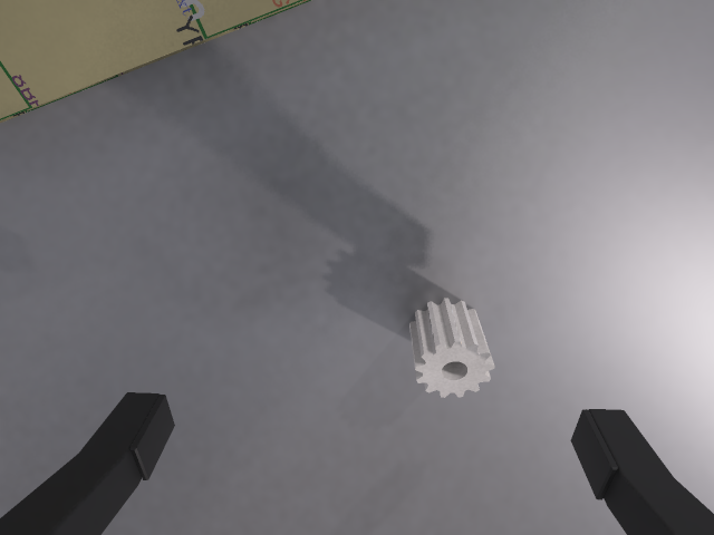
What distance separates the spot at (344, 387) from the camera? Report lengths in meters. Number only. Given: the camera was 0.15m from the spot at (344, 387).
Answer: 0.15
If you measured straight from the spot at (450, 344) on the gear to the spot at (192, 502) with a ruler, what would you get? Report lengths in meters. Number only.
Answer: 0.144
